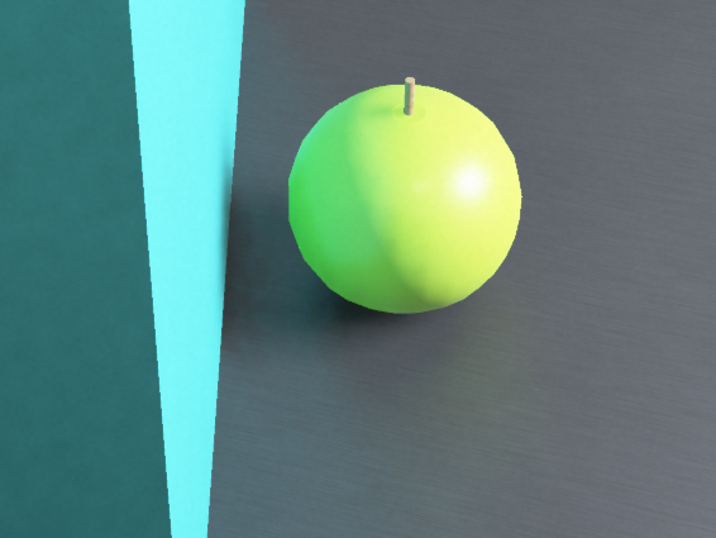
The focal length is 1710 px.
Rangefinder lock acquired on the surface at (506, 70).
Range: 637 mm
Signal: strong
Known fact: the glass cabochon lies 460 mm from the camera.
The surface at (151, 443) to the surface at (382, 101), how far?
roughly 198 mm
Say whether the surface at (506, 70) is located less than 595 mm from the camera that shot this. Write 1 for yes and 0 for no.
0
